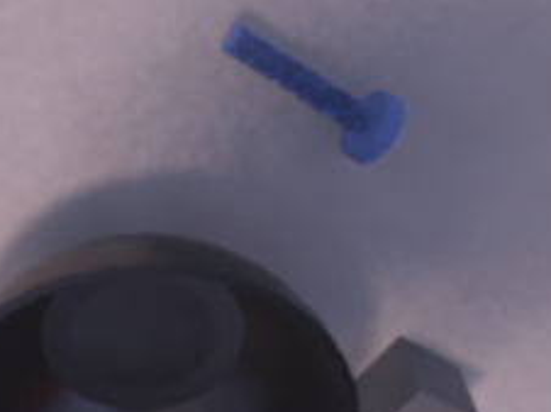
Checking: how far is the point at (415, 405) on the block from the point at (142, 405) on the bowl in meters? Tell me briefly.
Estimated: 0.084m.
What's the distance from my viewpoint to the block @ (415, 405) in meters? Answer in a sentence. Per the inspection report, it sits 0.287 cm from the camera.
I think there's been a mix-up: it looks like 0.287m, not 0.287 cm.
